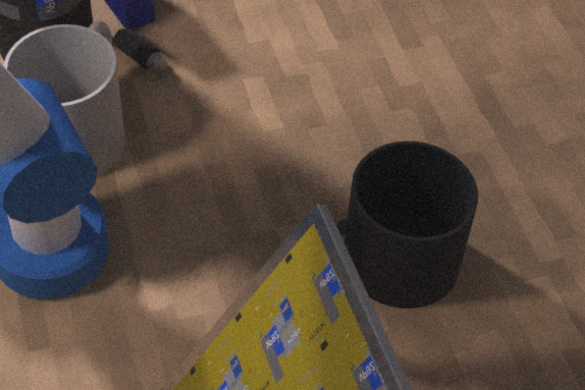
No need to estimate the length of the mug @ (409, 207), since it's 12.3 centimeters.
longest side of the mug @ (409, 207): 12.3 centimeters
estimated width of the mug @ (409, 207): 8.4 centimeters
